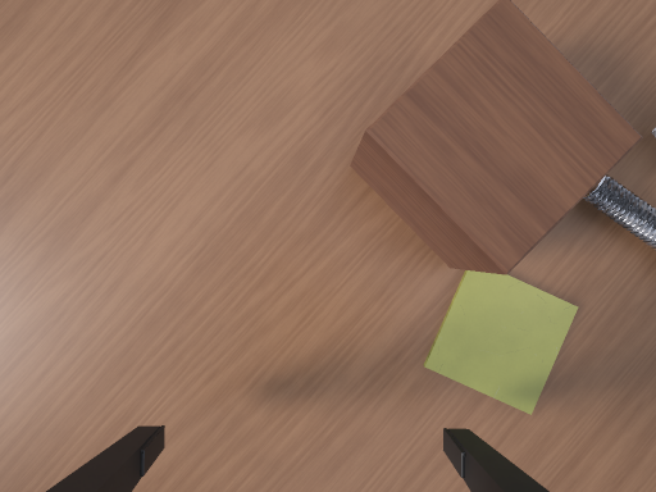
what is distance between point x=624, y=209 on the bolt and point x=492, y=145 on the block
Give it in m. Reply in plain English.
The 3D distance between point x=624, y=209 on the bolt and point x=492, y=145 on the block comes to 0.077m.
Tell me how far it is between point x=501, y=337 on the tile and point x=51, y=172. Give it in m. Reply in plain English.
The straight-line distance between point x=501, y=337 on the tile and point x=51, y=172 is 0.183m.
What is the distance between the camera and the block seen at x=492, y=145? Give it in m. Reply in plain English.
Seen from the camera, the block seen at x=492, y=145 lies at a depth of 0.124m.
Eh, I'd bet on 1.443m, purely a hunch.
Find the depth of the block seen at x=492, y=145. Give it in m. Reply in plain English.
Seen from the camera, the block seen at x=492, y=145 lies at a depth of 0.124m.
